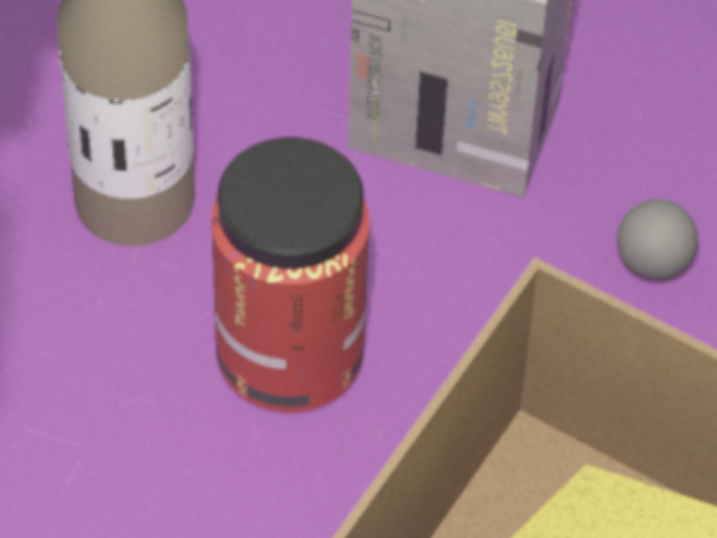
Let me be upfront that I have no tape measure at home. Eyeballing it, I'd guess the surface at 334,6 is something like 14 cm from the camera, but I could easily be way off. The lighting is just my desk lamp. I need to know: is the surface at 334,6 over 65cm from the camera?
yes
